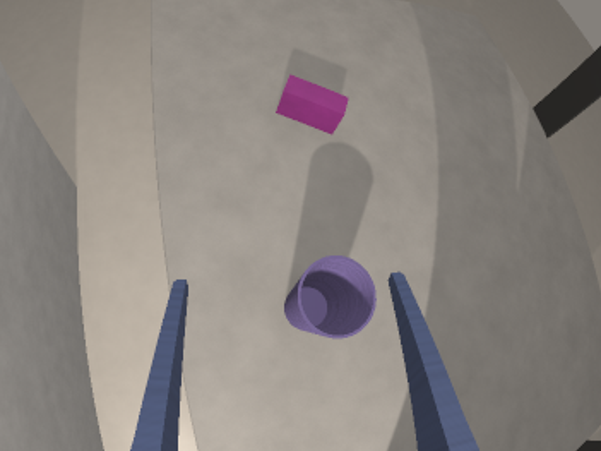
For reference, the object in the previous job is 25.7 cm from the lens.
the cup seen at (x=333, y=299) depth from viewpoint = 41.2 cm
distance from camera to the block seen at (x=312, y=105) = 46.4 cm
